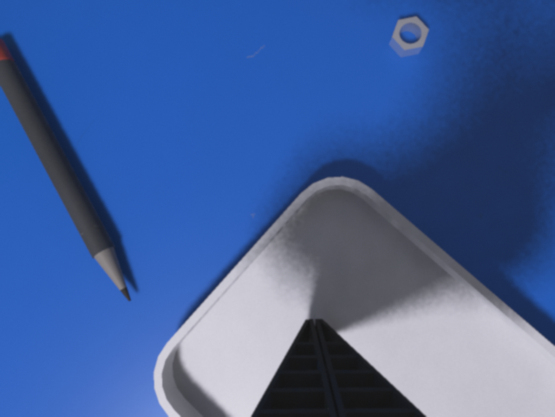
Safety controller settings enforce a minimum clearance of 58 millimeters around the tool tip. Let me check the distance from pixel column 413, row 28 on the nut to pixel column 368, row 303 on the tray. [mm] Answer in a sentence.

It's about 113 millimeters.

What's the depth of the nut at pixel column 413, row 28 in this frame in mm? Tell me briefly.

Roughly 170 millimeters from the viewpoint.

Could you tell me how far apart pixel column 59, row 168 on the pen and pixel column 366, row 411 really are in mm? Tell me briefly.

About 146 millimeters, straight-line.

